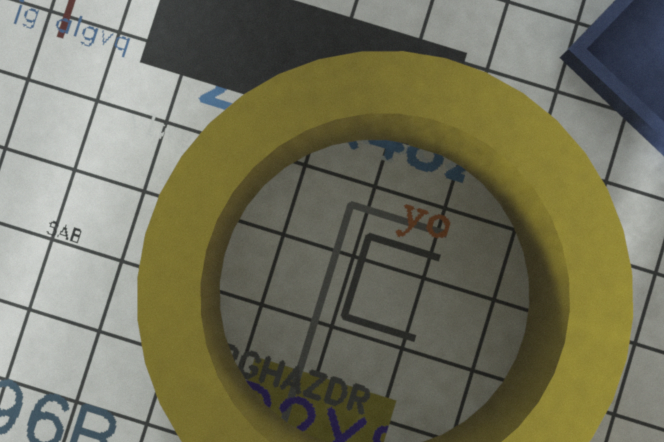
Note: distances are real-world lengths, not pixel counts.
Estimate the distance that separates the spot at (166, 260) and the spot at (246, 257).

5 cm.

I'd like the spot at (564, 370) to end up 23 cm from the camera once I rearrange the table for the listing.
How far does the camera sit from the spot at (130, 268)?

29.4 cm.

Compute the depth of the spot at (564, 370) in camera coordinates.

24.6 cm.

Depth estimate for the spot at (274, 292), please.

29.4 cm.

